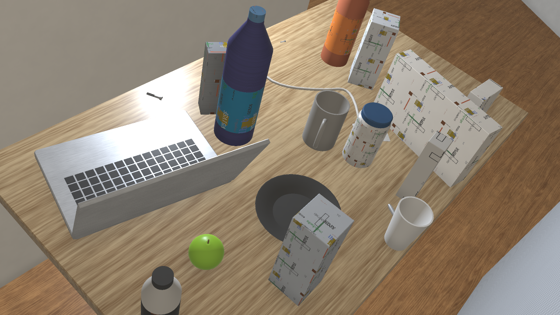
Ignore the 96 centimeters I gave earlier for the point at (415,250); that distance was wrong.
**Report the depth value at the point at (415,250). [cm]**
The point at (415,250) sits about 184 centimeters away.

